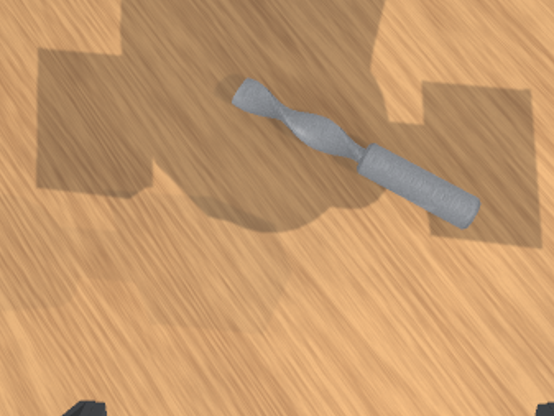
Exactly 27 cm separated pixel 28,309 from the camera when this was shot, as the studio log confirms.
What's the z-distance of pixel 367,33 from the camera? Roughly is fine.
25 cm
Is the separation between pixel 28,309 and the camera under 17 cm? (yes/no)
no
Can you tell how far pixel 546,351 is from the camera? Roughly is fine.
24 cm
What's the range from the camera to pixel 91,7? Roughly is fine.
27 cm
